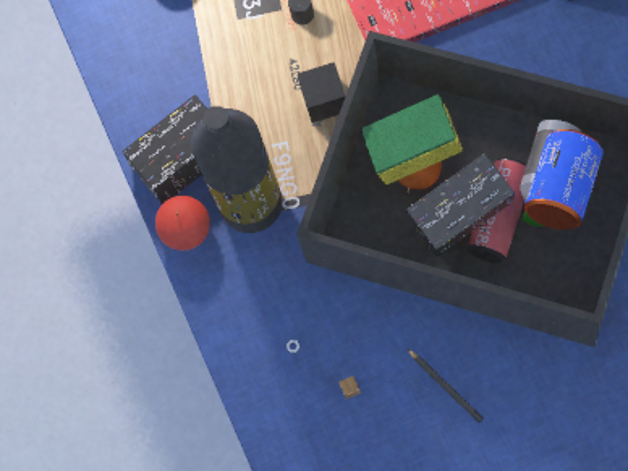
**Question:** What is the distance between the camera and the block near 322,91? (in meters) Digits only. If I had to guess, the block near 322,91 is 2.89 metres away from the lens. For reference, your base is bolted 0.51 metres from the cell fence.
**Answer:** 2.32

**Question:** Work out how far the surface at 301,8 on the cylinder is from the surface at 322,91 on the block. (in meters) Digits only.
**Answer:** 0.14

